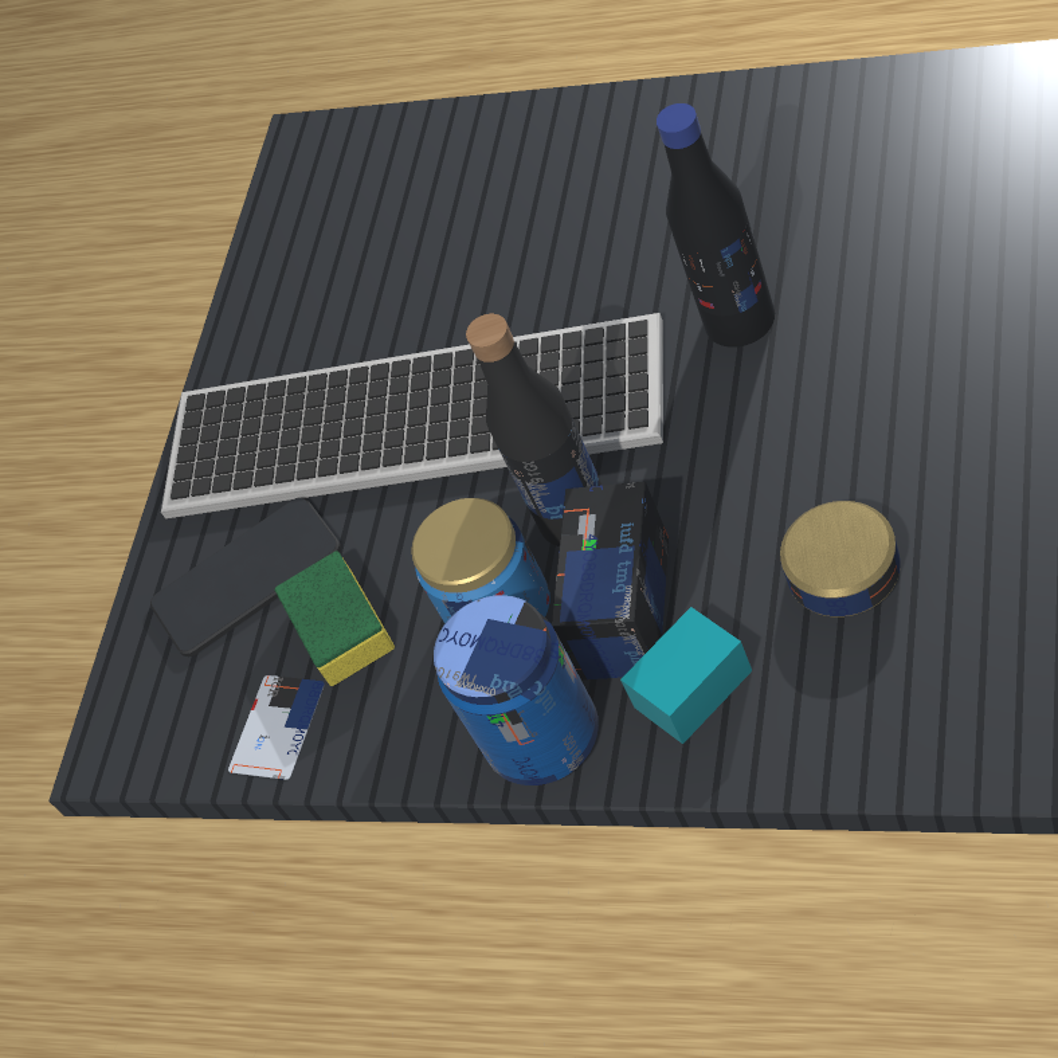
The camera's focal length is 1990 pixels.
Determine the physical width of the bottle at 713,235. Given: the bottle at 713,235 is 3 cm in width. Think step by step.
Real size ≈ 3.0 cm (given)
Answer: 3.0 cm
